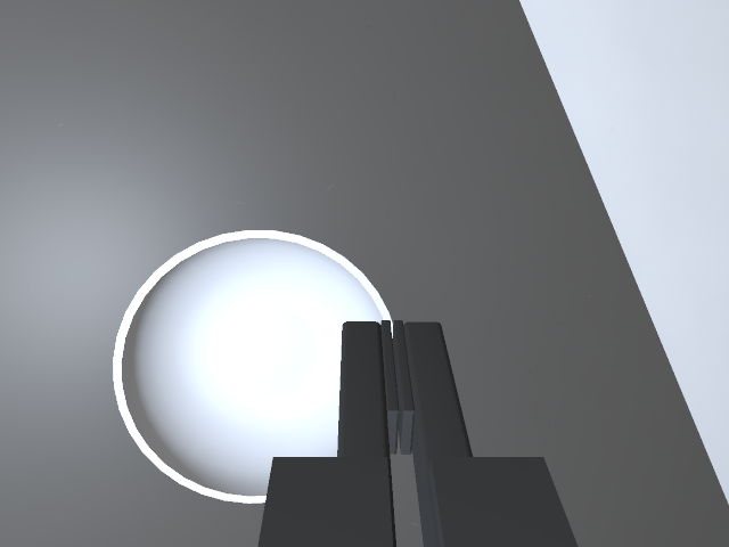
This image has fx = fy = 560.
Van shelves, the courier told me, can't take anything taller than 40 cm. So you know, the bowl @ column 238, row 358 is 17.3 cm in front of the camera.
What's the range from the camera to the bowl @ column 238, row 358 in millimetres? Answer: 173 millimeters
